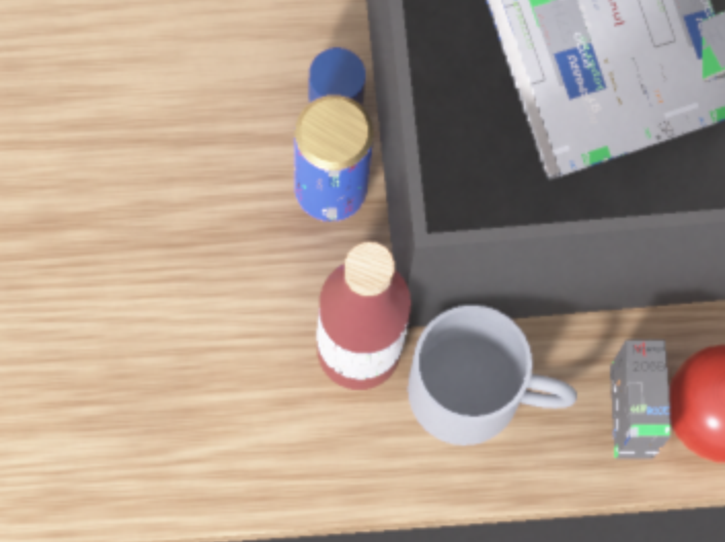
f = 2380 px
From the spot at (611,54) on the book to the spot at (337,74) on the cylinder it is 0.2 m.
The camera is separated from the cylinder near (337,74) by 1.7 m.
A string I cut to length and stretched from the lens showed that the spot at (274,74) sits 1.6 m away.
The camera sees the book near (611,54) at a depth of 1.5 m.
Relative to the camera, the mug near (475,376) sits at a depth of 1.5 m.
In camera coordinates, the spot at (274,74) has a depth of 1.6 m.
